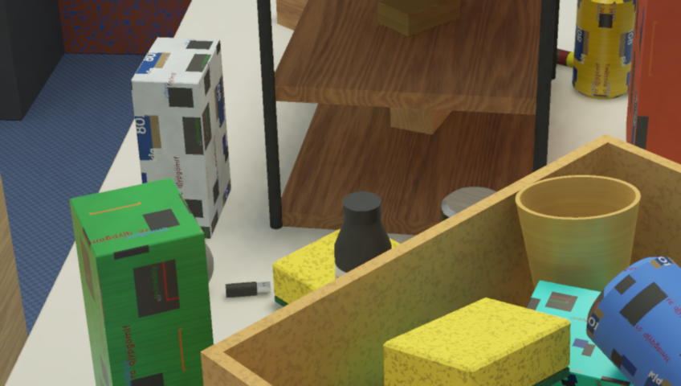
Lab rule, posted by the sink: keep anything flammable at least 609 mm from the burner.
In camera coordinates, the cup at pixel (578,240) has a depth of 976 mm.
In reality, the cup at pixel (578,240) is 77 mm wide.
